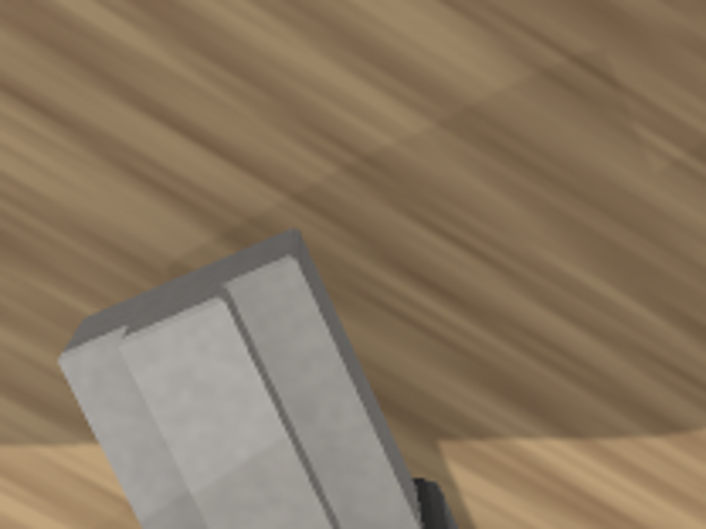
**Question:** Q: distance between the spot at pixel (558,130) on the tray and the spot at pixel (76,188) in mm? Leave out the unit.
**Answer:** 24

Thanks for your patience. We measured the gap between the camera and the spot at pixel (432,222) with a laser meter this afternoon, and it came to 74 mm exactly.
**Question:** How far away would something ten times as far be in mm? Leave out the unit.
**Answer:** 740

